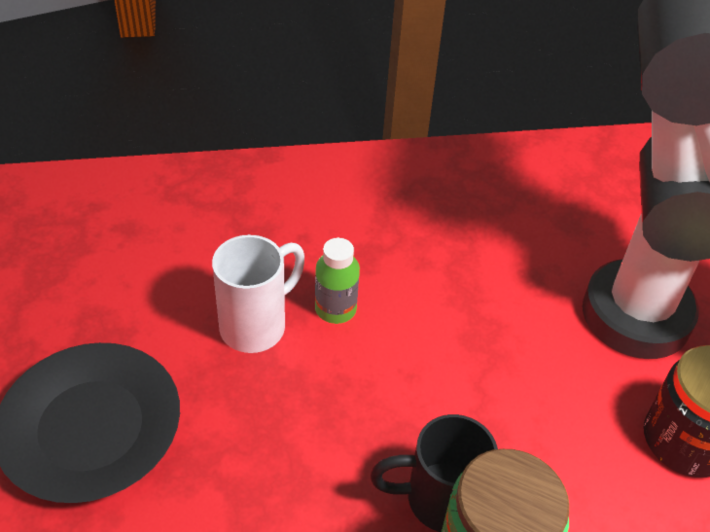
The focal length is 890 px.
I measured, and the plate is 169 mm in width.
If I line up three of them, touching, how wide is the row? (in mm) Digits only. 507
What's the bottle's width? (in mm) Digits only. 43
